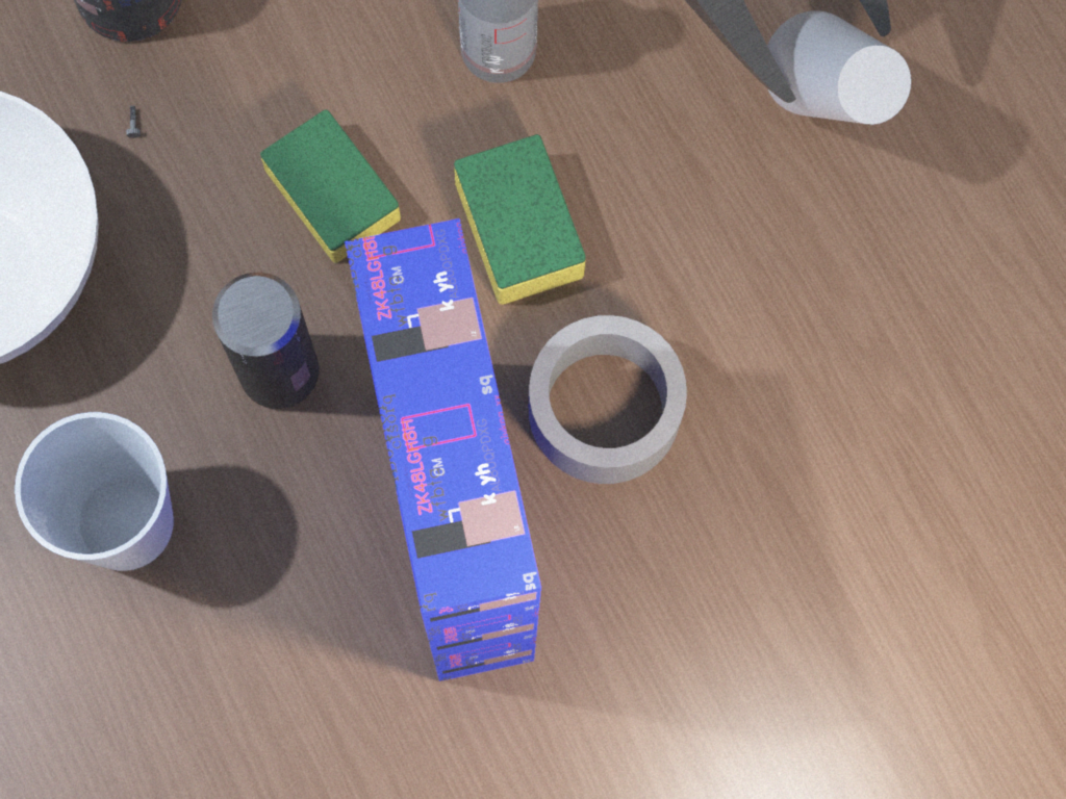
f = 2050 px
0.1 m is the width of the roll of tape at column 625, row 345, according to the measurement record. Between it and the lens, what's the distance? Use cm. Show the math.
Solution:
Actual span = 10.0 cm (as stated)
Opposite edges: (529, 399), (685, 399)
Apparent span = 685 - 529 = 156 px
Distance = focal length * actual span / apparent span = 2050 * 10.0 / 156 = 131.4 cm
